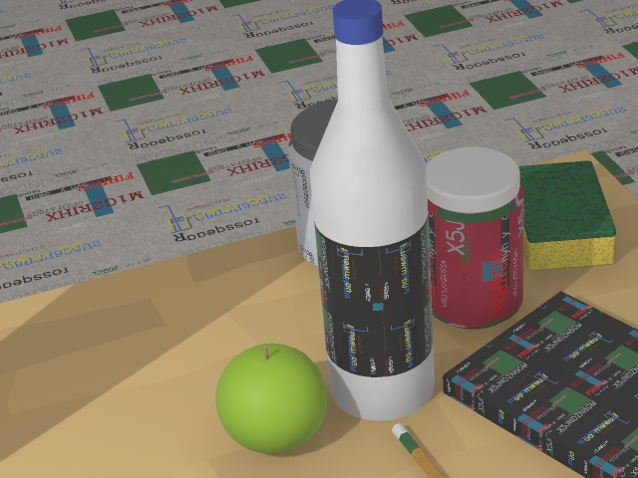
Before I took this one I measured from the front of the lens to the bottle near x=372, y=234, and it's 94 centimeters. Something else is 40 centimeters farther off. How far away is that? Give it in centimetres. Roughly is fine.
134
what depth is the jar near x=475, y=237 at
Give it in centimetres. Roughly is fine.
105
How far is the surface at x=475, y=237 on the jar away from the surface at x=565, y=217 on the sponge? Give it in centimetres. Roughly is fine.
14
